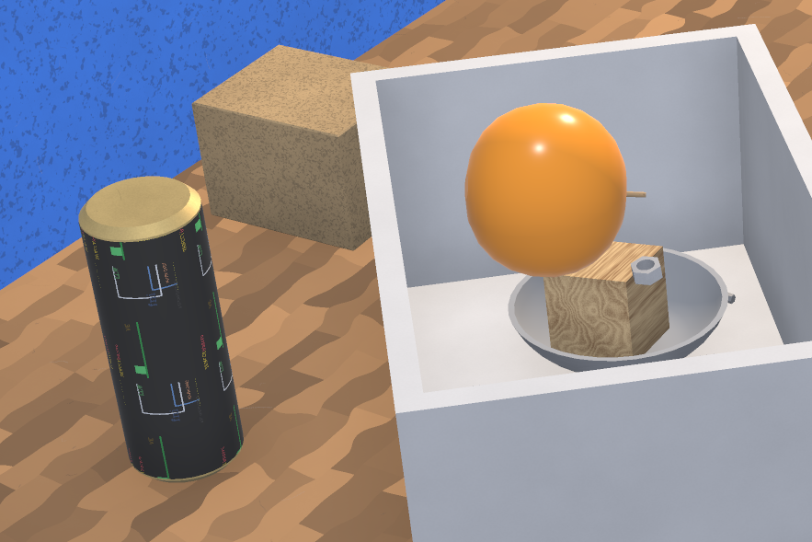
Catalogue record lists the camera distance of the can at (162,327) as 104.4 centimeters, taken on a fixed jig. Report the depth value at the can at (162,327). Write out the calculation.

Distance from the camera ≈ 104.4 cm (from the question)
No estimate is needed, so the answer is 104.4 cm.
